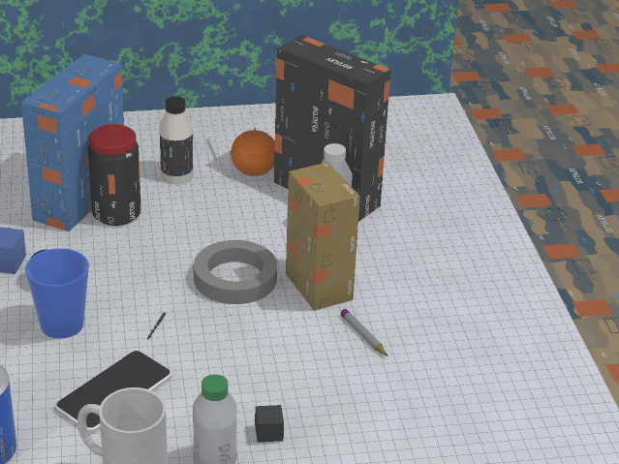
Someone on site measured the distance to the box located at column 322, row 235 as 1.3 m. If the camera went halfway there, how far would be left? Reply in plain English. That would be 0.65 m.
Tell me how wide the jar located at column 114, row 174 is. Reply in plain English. 0.05 m wide.
